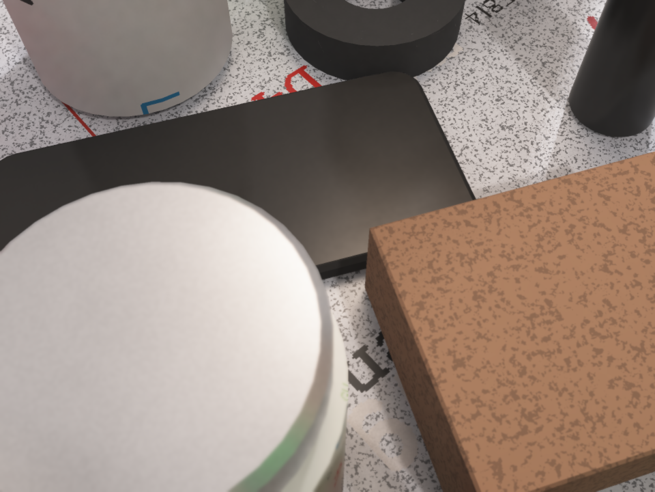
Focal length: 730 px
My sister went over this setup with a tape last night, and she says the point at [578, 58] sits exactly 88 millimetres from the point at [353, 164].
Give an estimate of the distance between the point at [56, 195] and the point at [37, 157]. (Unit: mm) 15 mm
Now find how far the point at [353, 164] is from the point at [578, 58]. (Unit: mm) 88 mm
